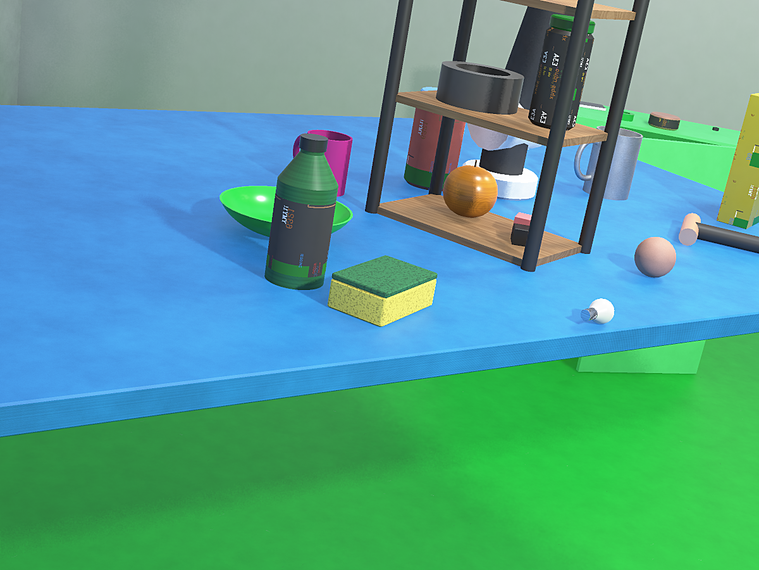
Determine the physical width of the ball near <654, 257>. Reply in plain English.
The width across the ball near <654, 257> works out to 52 mm.

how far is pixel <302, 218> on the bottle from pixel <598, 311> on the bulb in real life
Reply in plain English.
From pixel <598, 311> on the bulb to pixel <302, 218> on the bottle it is 349 mm.

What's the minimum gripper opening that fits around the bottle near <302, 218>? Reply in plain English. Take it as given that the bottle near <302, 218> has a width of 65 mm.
The span of the bottle near <302, 218> from edge to edge is 65 mm.

